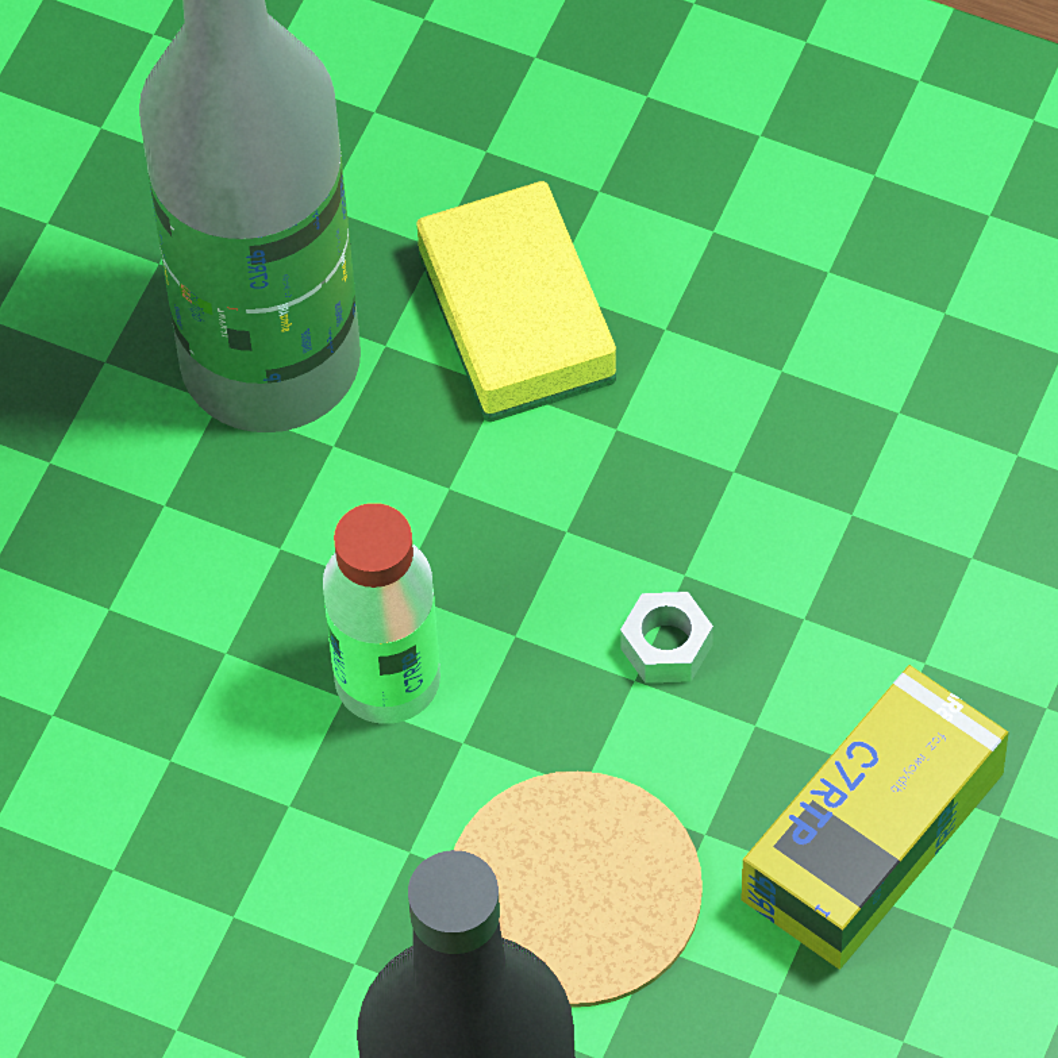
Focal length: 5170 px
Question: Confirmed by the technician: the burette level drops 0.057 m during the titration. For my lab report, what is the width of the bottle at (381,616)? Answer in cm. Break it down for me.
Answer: Distance from the camera ≈ 200.6 cm
Edges: (327, 618), (433, 608)
Size in pixels = √((433 - 327)² + (618 - 608)²) = 106 px
Real size = distance from the camera × size in pixels / focal length = 200.6 × 106 / 5170 = 4.1 cm
